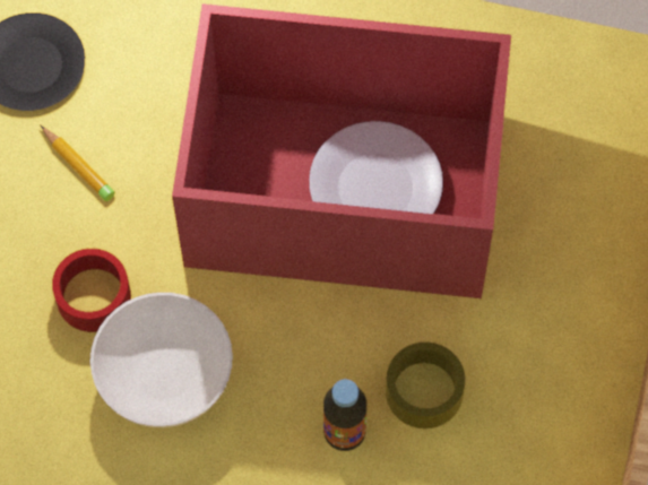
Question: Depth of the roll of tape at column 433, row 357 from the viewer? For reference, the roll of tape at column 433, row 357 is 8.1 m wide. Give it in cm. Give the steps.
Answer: 8.1 m can't be right, so I'll go by the picture.
Real span ≈ 9.5 cm
Edges: (386, 384), (464, 384)
Apparent span = 464 - 386 = 78 px
Focal length ≈ 2190 px
Distance from the camera = focal length * real span / apparent span = 2190 * 9.5 / 78 = 266.7 cm
